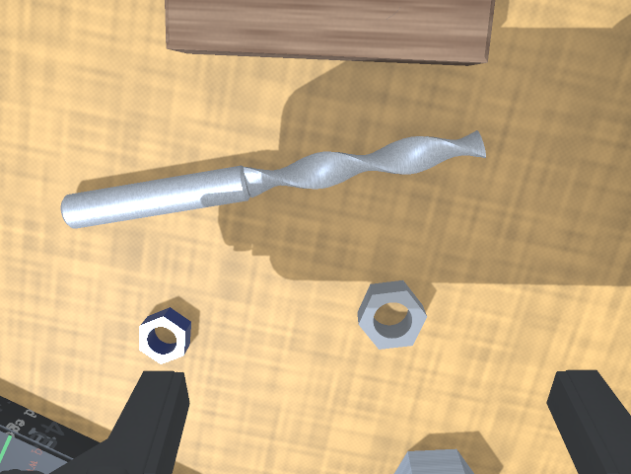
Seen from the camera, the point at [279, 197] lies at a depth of 14.6 centimeters.
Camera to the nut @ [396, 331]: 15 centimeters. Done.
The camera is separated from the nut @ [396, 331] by 15 centimeters.
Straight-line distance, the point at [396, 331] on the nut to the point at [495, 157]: 5.4 centimeters.
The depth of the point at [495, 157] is 14.1 centimeters.
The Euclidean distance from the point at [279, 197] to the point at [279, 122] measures 2 centimeters.
